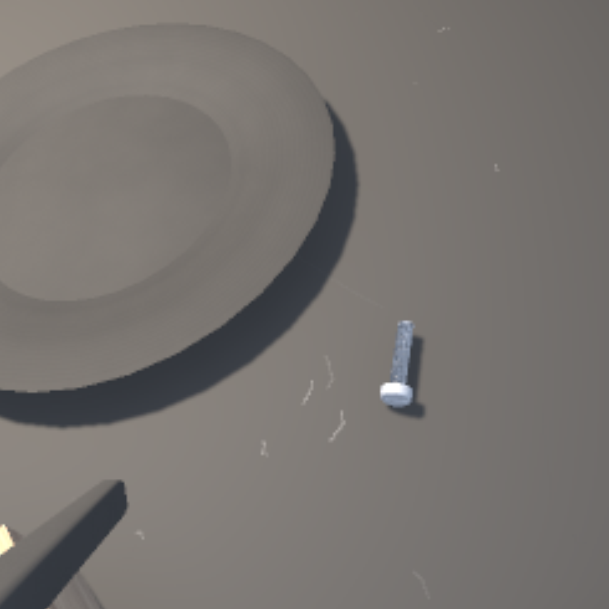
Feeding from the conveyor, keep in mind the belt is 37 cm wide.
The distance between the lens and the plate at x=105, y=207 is 31 cm.
